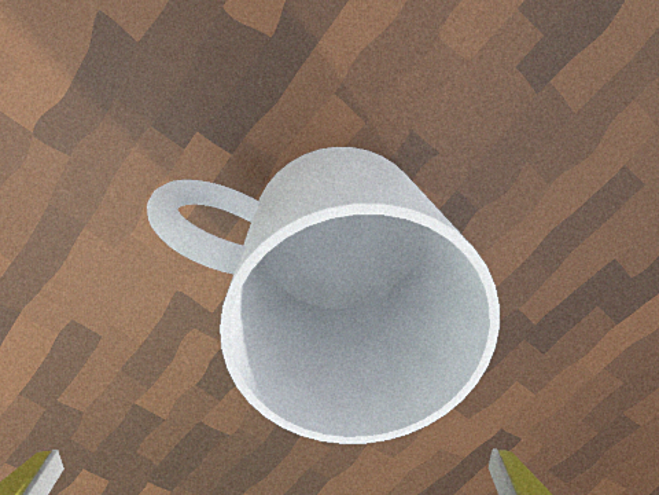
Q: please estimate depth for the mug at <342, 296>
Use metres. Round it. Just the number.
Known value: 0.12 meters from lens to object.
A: 0.12
